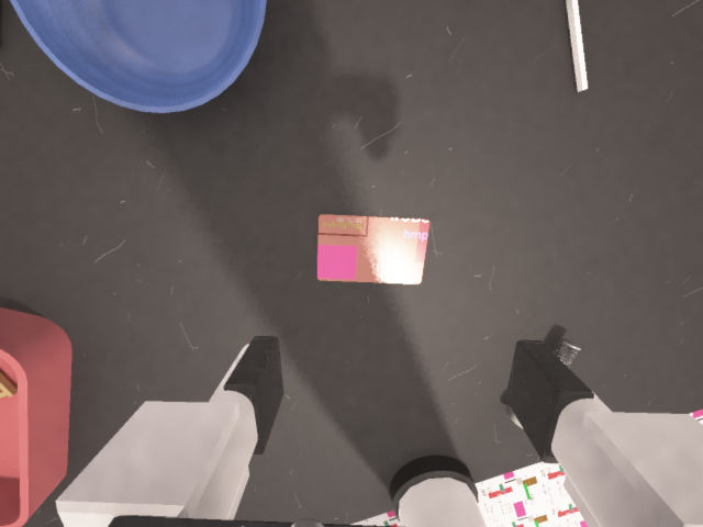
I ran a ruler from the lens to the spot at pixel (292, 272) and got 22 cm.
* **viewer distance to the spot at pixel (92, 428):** 26 cm.
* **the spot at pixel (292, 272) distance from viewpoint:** 22 cm.
